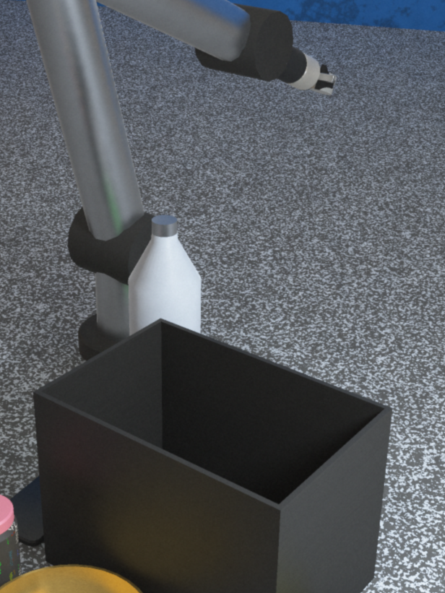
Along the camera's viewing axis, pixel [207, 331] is 1595 millimetres out.
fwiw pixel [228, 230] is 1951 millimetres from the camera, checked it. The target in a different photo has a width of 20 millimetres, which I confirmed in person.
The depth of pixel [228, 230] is 1951 millimetres.
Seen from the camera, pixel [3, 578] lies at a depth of 1034 millimetres.
